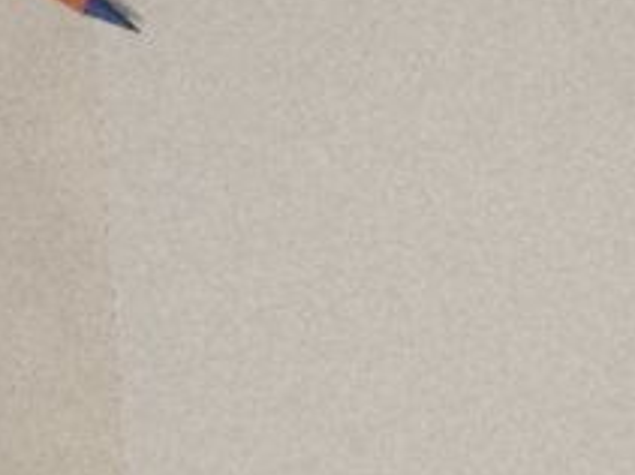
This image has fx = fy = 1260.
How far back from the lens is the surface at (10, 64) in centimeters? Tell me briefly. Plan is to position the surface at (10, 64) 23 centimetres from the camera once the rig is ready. Looks like 44.7 centimetres.
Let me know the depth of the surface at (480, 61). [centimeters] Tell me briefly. About 38.6 centimetres.
